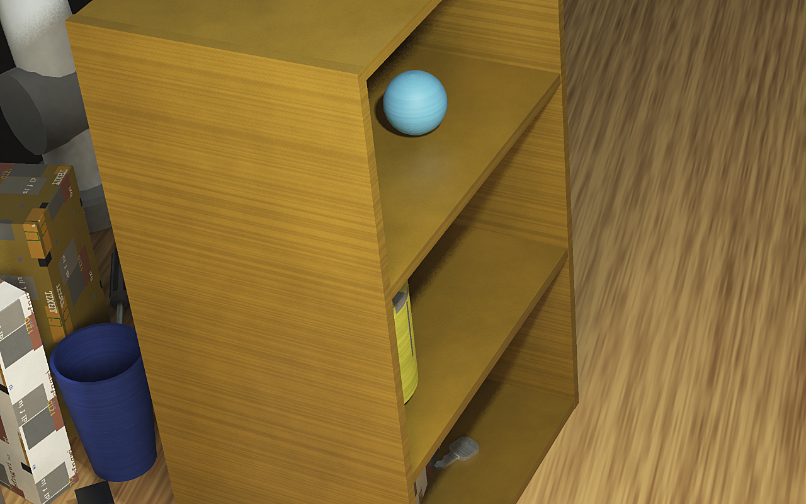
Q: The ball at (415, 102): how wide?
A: 39 millimeters.
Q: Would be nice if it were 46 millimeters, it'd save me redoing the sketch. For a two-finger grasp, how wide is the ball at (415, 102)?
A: 39 millimeters.
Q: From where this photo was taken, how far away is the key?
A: 1248 millimeters.
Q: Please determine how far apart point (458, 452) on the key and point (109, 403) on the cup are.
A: 249 millimeters.
